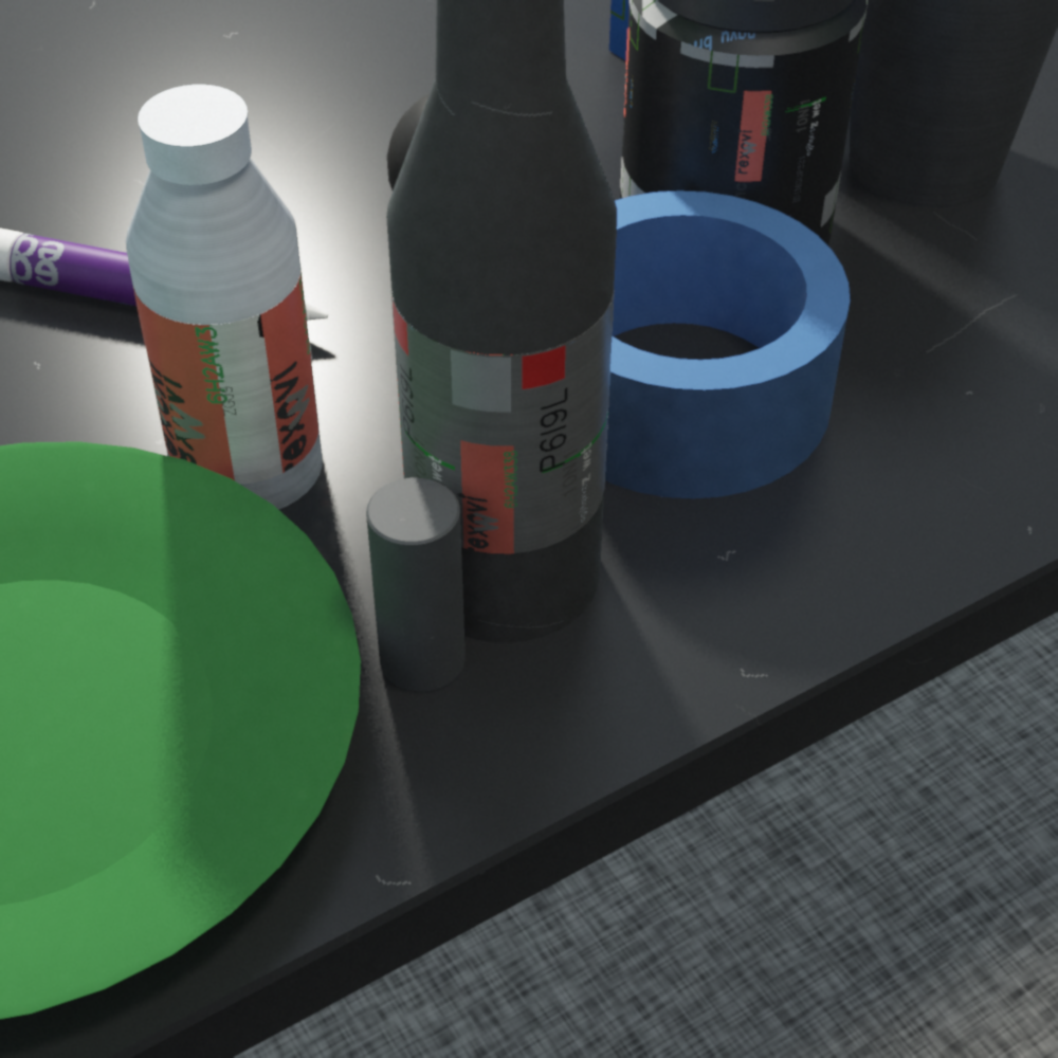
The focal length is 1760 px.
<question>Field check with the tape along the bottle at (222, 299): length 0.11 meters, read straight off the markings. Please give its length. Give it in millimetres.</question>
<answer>110 millimetres.</answer>
